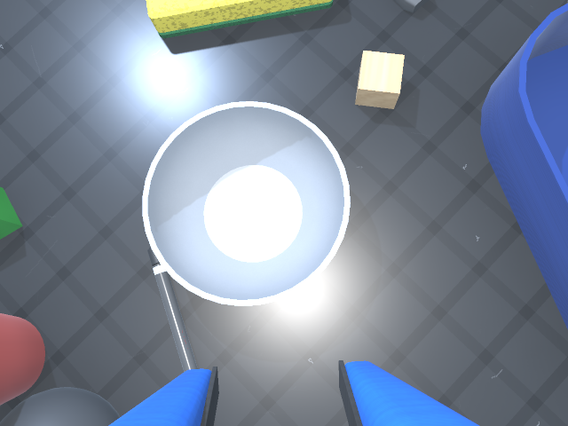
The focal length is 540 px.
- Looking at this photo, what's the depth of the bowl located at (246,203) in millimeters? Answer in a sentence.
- I'd say 319 mm.
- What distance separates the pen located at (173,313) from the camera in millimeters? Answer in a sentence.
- It's roughly 306 mm from the lens.
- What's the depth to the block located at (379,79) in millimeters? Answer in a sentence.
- The depth is 308 mm.
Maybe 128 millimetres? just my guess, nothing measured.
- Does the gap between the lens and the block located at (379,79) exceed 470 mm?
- No.
